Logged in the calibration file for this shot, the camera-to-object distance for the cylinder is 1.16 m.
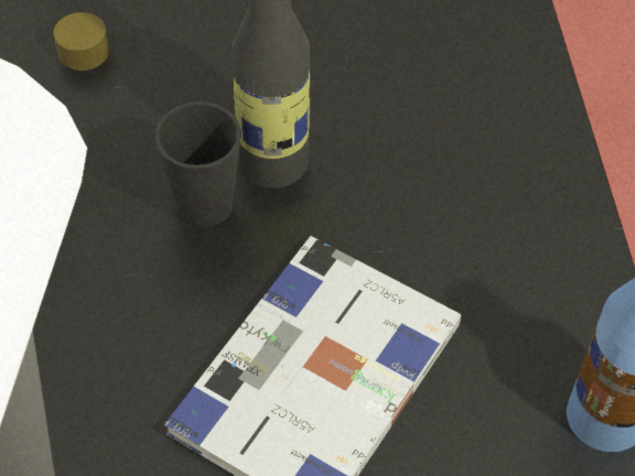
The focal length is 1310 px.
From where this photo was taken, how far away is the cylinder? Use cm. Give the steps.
Depth = 116.0 cm (from the question)
No estimate is needed, so the answer is 116.0 cm.
